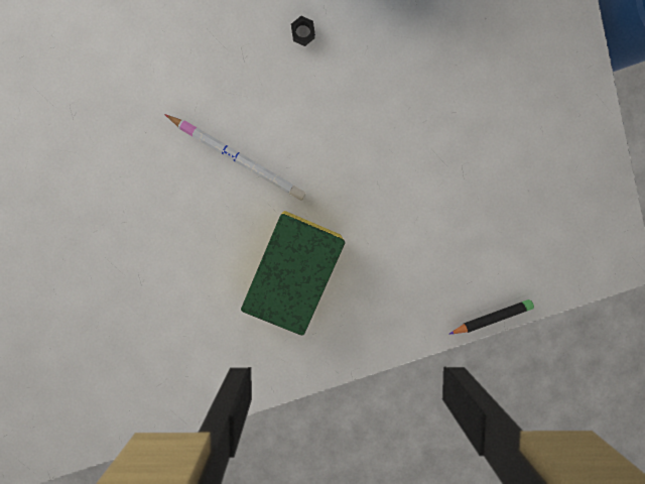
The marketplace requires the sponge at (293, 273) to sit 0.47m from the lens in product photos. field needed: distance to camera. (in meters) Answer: 0.36 m
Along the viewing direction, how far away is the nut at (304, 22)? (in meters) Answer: 0.36 m
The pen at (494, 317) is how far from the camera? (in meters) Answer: 0.404 m
